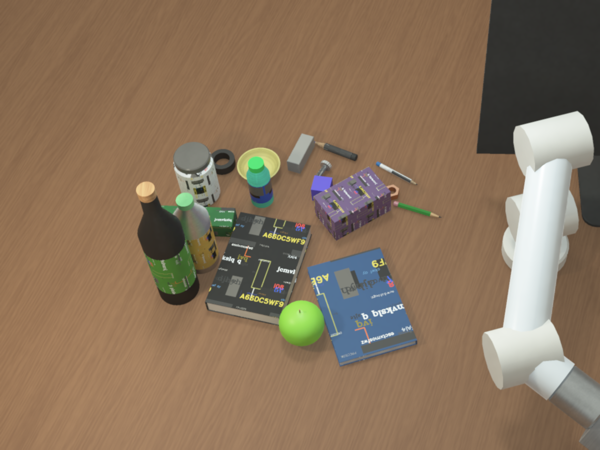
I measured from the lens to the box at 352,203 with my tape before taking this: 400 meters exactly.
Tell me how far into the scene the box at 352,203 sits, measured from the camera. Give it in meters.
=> Roughly 1.83 meters. The 400 meters figure must have the wrong number or unit.
